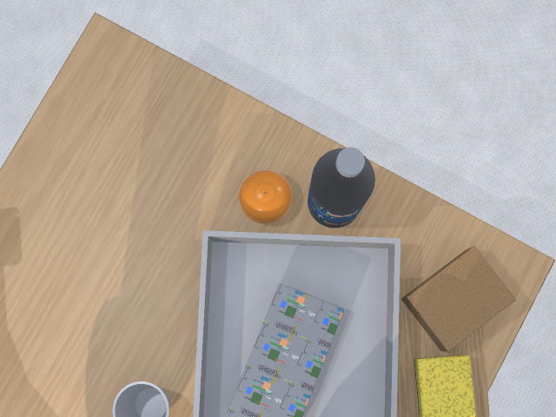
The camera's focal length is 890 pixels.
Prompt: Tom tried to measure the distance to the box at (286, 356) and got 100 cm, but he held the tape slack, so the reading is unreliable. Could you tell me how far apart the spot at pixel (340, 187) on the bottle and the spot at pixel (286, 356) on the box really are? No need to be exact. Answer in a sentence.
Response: The straight-line distance between the spot at pixel (340, 187) on the bottle and the spot at pixel (286, 356) on the box is 28 cm.

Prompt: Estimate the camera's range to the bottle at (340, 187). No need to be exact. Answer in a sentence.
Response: Relative to the camera, the bottle at (340, 187) sits at a depth of 102 cm.

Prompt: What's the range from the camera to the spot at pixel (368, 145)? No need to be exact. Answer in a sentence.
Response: The spot at pixel (368, 145) sits 197 cm from the camera.

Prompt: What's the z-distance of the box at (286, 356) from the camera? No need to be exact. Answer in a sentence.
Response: The scene depth at the box at (286, 356) is 119 cm.

